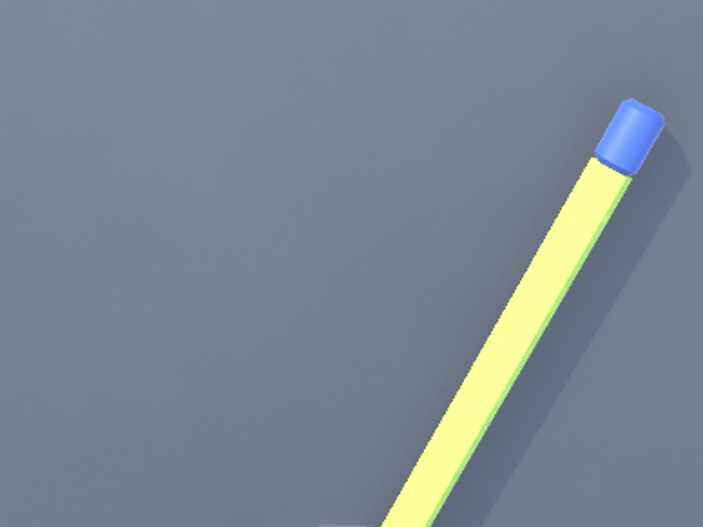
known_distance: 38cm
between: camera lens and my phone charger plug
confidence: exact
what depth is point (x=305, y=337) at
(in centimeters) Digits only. 19.4
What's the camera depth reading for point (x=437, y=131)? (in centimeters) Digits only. 18.3
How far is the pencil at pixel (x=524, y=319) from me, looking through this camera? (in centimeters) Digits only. 18.5
